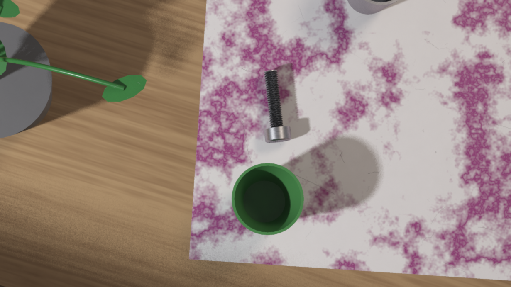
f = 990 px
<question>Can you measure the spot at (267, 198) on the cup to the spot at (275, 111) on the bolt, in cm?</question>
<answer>I get 10.1 centimetres.</answer>
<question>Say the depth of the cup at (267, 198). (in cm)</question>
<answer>It's about 114.2 centimetres away.</answer>
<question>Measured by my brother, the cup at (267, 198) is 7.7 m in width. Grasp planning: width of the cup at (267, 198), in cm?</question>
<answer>I think there's been a mix-up: it looks like 7.7 centimetres, not 7.7 m.</answer>
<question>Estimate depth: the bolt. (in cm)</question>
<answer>113.3 centimetres from the camera.</answer>
